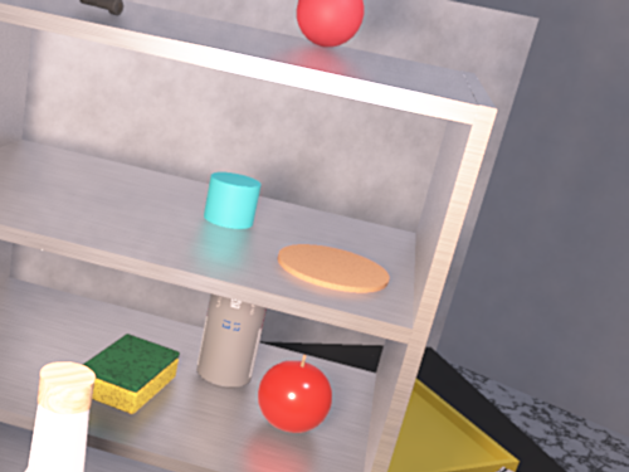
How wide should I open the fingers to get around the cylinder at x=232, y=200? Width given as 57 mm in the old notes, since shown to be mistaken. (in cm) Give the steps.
Depth ≈ 71.0 cm
Endpoints: (207, 195), (256, 205)
Apparent size = √((256 - 207)² + (205 - 195)²) = 50 px
Focal length ≈ 840 px
True size = depth · apparent size / focal length = 71.0 · 50 / 840 = 4.2 cm
